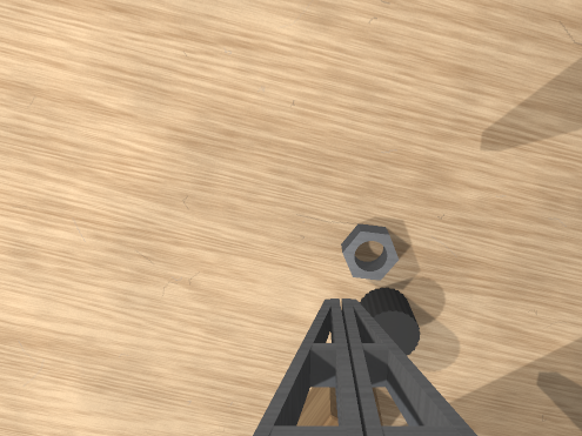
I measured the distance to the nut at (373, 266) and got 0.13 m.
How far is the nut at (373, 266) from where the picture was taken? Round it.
0.13 m

